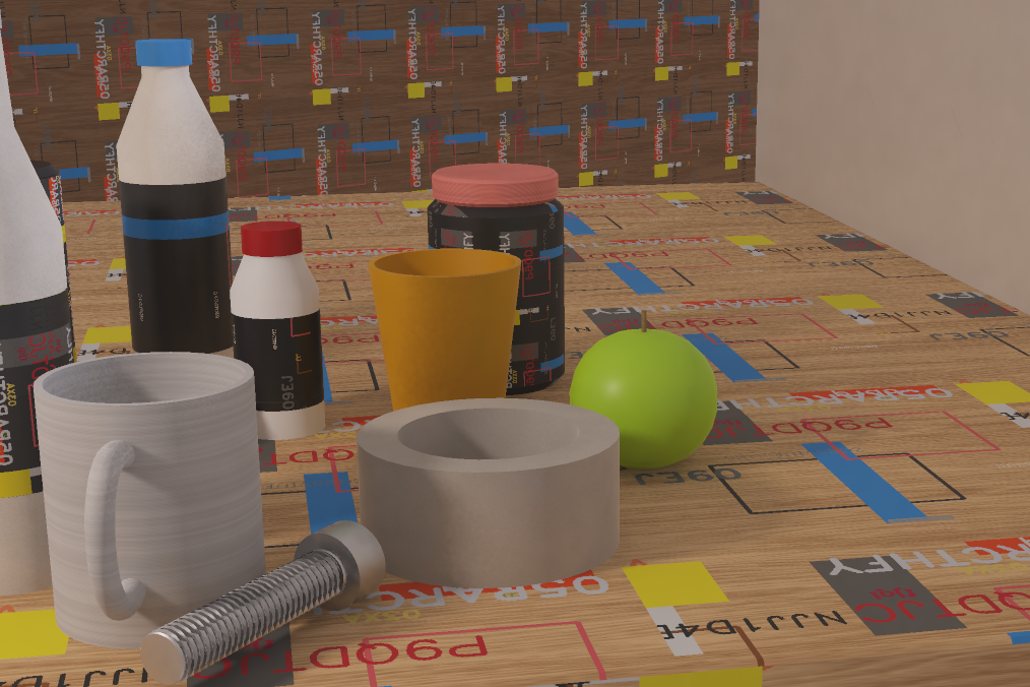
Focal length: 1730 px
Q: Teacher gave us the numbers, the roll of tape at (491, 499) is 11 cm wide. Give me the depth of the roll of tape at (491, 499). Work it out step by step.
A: Actual size: about 11.0 cm (from the question)
Opposite edges: (359, 493), (619, 493)
Size in the image = 619 - 359 = 260 px
Distance = focal length * actual size / size in the image = 1730 * 11.0 / 260 = 73.2 cm
